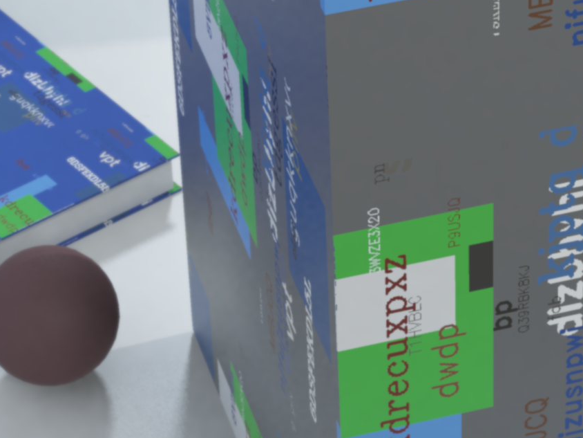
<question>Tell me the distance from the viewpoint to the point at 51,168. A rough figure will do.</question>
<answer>Close to 1.01 meters.</answer>
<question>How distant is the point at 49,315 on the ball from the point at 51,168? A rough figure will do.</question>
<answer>I'd say 0.09 meters.</answer>
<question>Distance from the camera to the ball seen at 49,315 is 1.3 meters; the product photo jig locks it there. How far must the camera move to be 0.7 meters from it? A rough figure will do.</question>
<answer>It works out to 0.6 meters.</answer>
